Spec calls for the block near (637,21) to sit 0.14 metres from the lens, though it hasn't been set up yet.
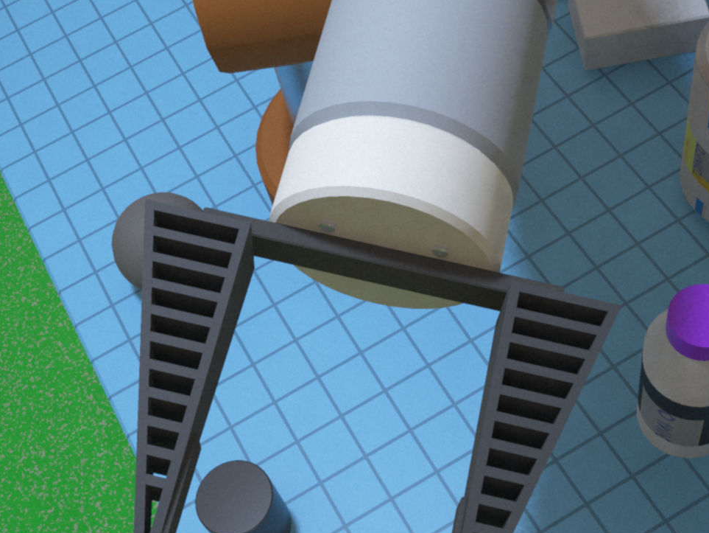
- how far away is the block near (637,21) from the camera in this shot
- ~0.67 metres.
